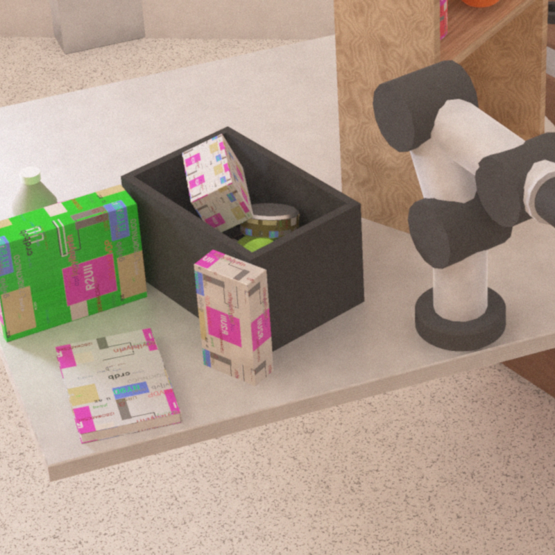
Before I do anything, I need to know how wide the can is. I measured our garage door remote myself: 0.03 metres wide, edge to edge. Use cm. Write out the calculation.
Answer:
Distance from the camera ≈ 280.1 cm
Endpoints: (244, 221), (298, 221)
Span in pixels = 298 - 244 = 54 px
Focal length ≈ 1960 px
True span = distance from the camera * span in pixels / focal length = 280.1 * 54 / 1960 = 7.7 cm
